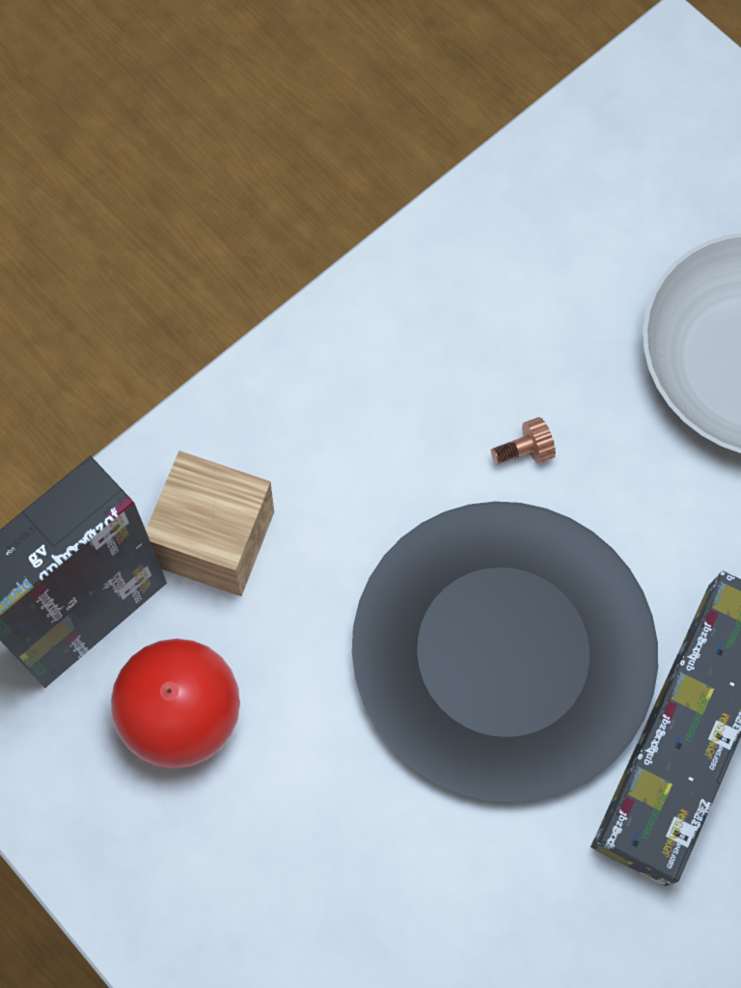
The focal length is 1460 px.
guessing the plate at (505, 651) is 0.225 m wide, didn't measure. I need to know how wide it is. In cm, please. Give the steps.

Depth ≈ 90.8 cm
Endpoints: (352, 652), (657, 652)
Apparent span = 657 - 352 = 305 px
Physical span = depth · apparent span / focal length = 90.8 · 305 / 1460 = 19.0 cm
